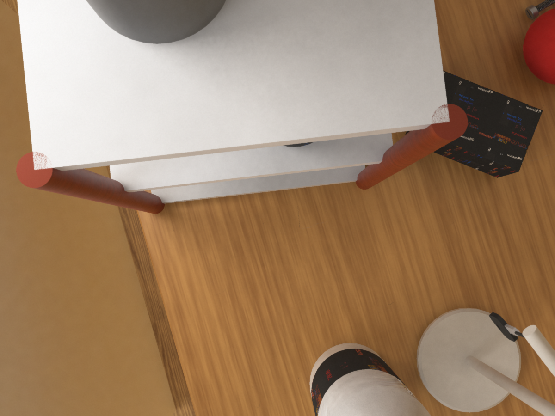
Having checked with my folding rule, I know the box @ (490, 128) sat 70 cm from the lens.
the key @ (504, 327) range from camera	45 cm
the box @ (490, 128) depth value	70 cm
